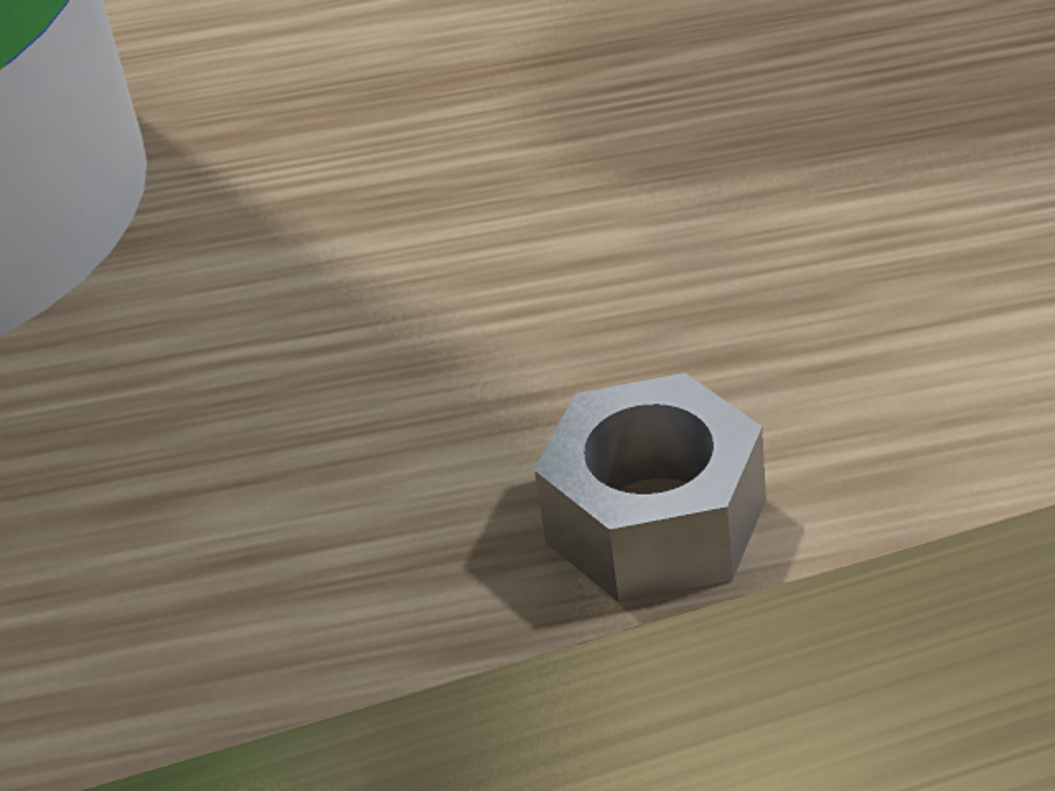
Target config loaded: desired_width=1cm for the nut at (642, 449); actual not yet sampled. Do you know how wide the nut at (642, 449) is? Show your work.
Depth ≈ 27.5 cm
Opposite edges: (541, 508), (764, 466)
Size in pixels = √((764 − 541)² + (508 − 466)²) = 227 px
Focal length ≈ 2160 px
True size = depth × size in pixels ÷ focal length = 27.5 × 227 ÷ 2160 = 2.9 cm
